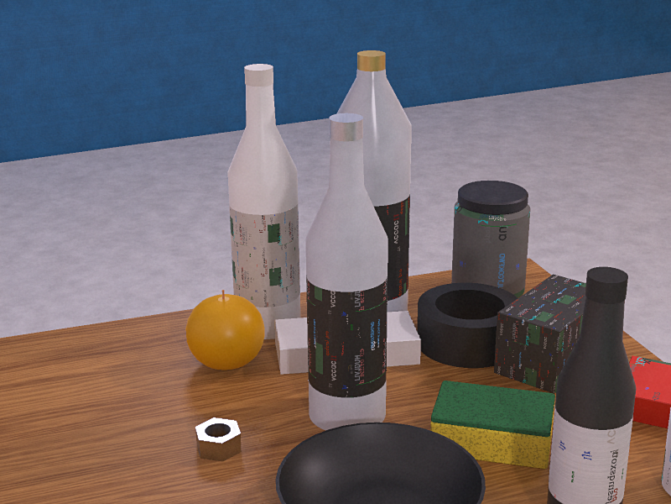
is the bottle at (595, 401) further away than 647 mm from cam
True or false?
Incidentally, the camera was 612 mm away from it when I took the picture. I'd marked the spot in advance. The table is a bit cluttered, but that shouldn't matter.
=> false
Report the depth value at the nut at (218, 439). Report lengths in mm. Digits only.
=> 743
